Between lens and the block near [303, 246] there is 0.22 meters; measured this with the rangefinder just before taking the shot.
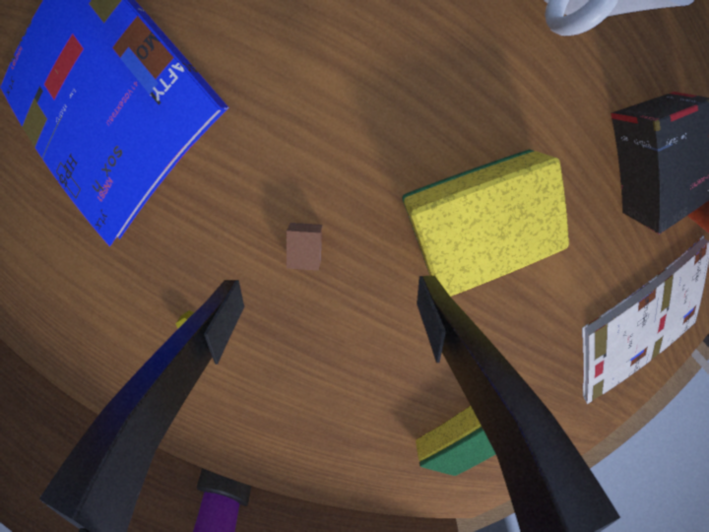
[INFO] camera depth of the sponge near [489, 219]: 0.19 meters
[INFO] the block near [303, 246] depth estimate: 0.22 meters
